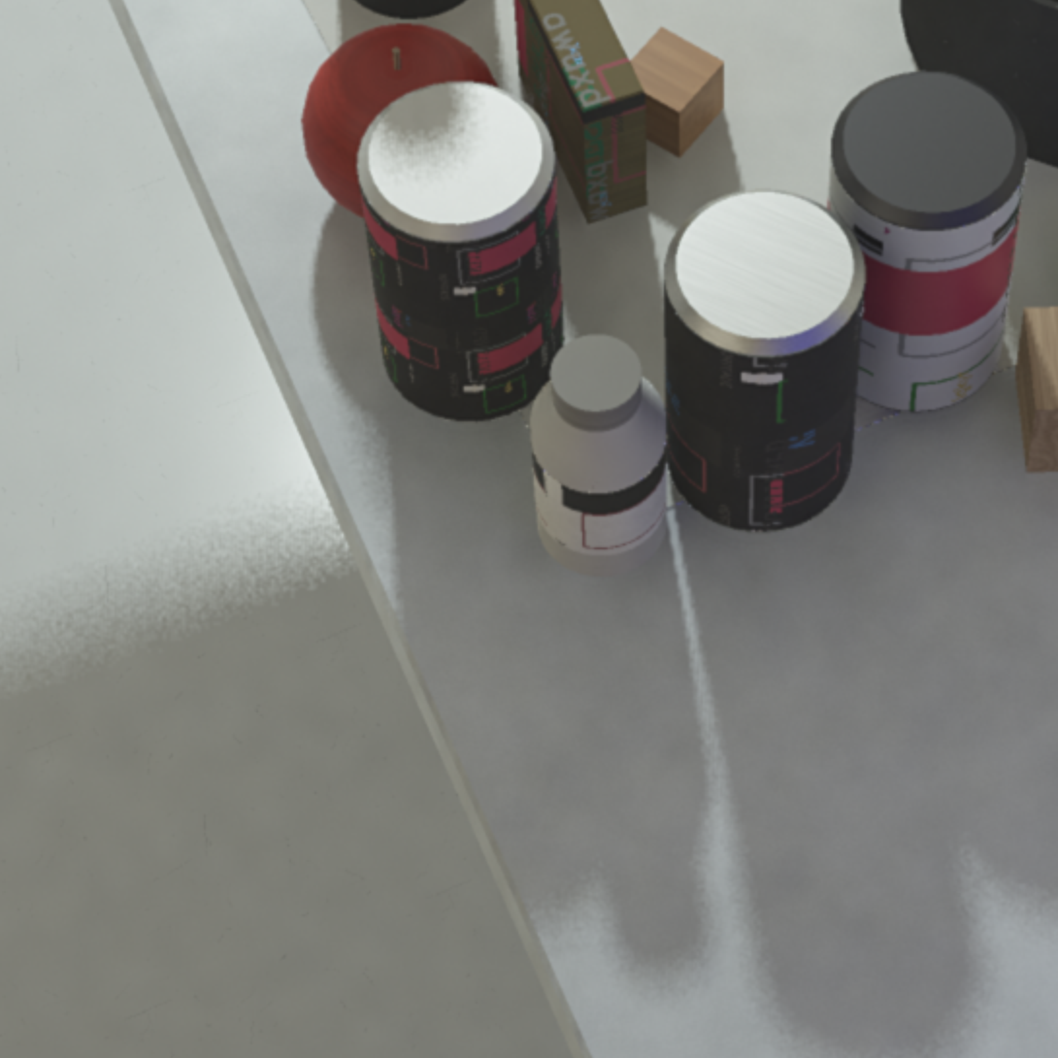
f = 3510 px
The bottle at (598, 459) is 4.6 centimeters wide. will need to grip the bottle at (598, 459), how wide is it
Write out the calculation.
Actual size = 4.6 cm (as stated)
So the width is 4.6 cm.
